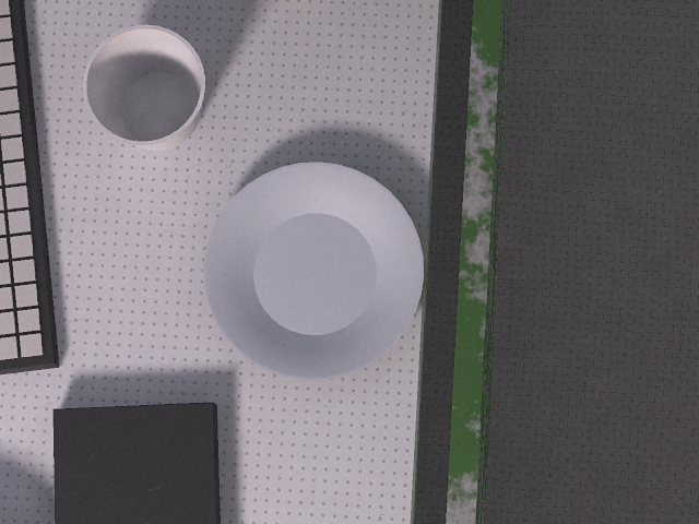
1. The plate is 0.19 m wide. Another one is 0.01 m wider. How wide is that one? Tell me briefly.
That would be 0.2 m.
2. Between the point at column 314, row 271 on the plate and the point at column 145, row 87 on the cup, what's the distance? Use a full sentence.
A straight line from the point at column 314, row 271 on the plate to the point at column 145, row 87 on the cup would be 0.22 m long.
